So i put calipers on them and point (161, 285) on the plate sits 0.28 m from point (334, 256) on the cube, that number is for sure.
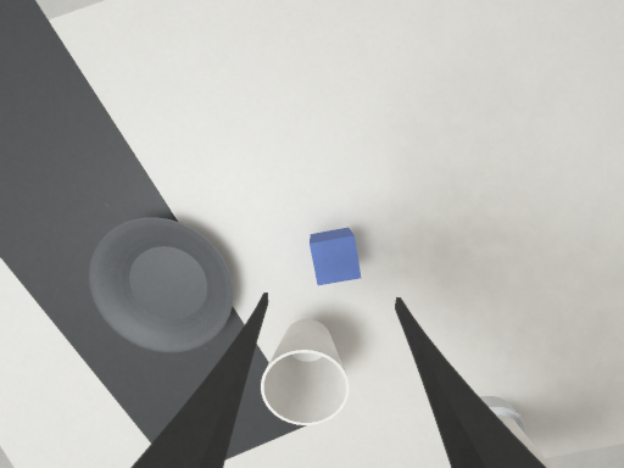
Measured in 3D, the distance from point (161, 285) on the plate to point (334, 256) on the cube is 0.28 m.
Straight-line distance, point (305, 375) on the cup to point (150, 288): 0.281 m.
